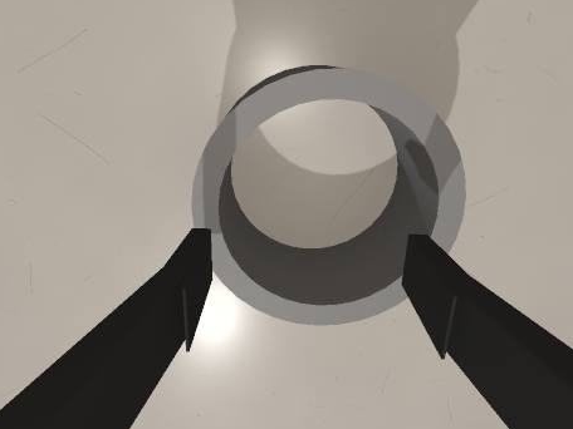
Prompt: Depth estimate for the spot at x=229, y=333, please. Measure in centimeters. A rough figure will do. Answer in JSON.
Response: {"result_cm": 22}

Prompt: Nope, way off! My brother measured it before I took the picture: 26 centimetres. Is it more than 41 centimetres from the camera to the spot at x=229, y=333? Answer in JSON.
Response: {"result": false}

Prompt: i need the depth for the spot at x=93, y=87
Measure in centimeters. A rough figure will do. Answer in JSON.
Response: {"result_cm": 20}

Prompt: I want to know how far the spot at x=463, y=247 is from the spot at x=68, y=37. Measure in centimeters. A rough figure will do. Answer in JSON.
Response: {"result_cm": 24}

